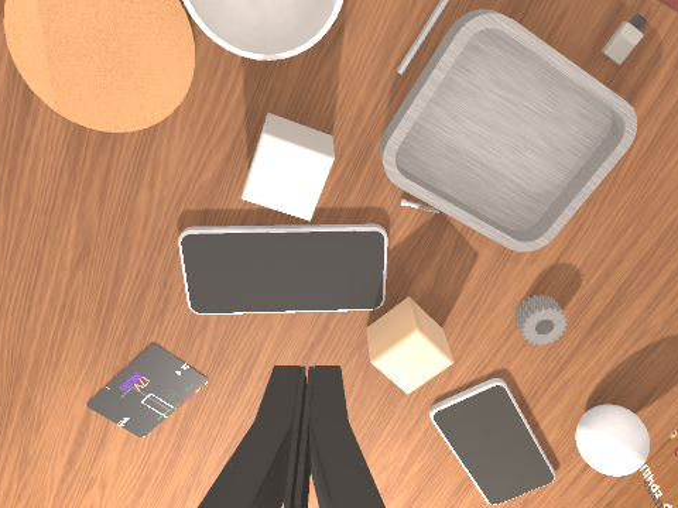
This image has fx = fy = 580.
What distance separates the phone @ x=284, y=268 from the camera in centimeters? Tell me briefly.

Maybe 40.3 centimeters.

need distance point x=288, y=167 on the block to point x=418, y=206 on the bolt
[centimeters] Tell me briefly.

My estimate is 10.2 centimeters.

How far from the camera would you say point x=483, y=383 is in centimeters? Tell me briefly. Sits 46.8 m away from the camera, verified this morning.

About 46.8 centimeters, going by the photo. Is 46.8 m a typo?

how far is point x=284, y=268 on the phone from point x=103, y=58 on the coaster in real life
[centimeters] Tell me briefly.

About 16.9 centimeters.

